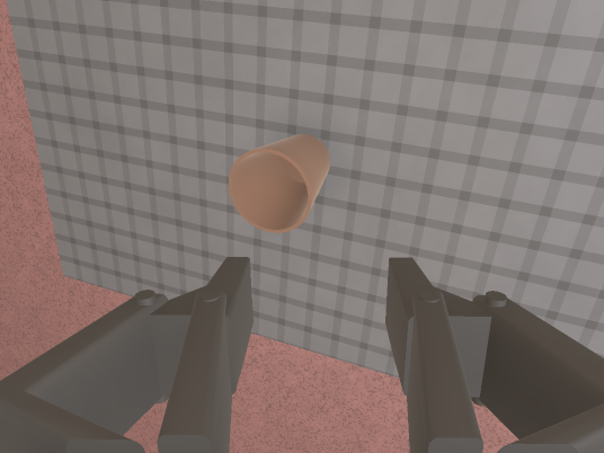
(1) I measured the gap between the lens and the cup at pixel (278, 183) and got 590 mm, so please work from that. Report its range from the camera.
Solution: 590 mm
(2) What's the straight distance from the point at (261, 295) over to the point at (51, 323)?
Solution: 2547 mm
